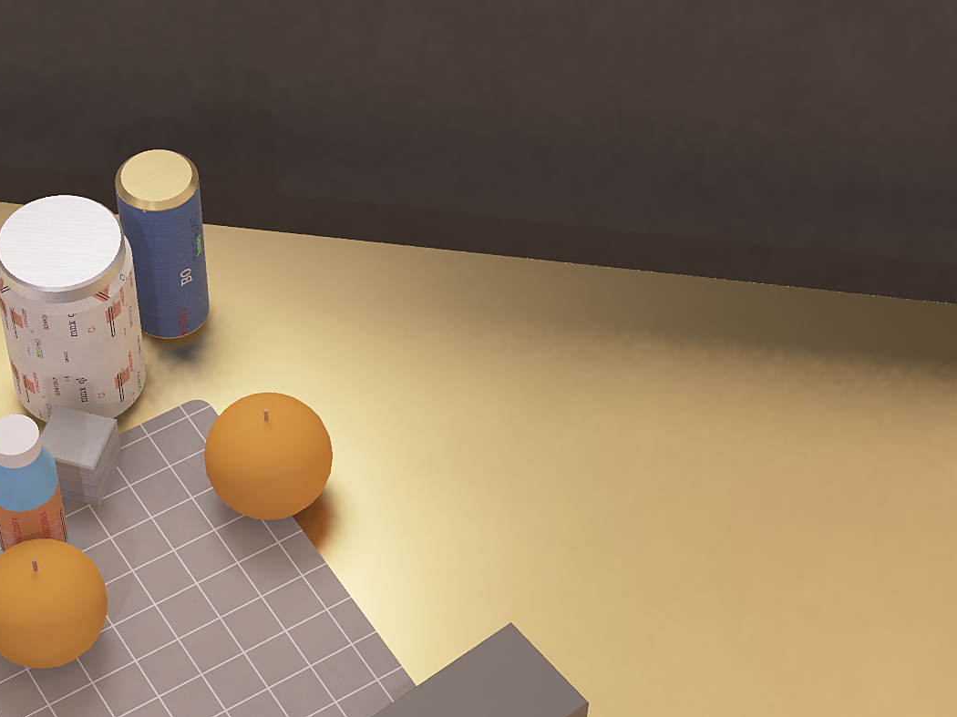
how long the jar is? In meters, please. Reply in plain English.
Somewhere around 0.14 m.
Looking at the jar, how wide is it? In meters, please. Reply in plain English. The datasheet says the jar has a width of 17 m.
About 0.08 m, going by the photo. Is 17 m a typo?
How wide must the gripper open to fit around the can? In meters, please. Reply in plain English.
Looks like 0.05 m.
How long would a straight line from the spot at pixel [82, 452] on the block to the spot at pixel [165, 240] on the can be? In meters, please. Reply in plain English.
About 0.15 m.
